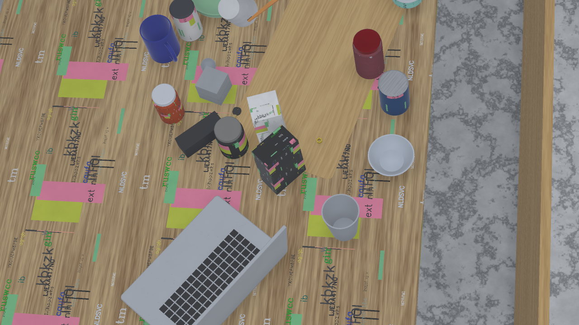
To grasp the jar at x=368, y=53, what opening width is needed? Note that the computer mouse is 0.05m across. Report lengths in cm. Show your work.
Distance from the camera ≈ 280.8 cm
Endpoints: (354, 55), (382, 52)
Size in pixels = √((382 − 354)² + (55 − 52)²) = 28 px
Focal length ≈ 1140 px
True size = distance from the camera × size in pixels / focal length = 280.8 × 28 / 1140 = 6.9 cm
